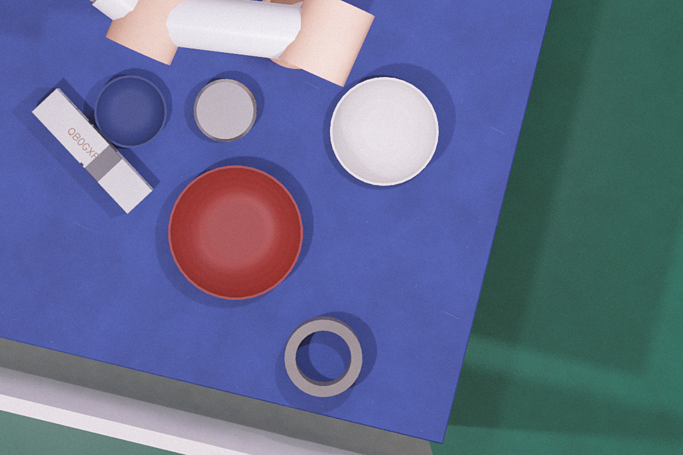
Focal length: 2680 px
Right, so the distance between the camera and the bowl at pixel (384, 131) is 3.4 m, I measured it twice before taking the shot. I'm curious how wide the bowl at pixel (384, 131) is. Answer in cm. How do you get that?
Distance from the camera ≈ 340.0 cm, as given
Endpoints: (346, 169), (422, 93)
Size in the image = √((422 - 346)² + (169 - 93)²) = 107 px
True size = distance from the camera × size in the image / focal length = 340.0 × 107 / 2680 = 13.6 cm
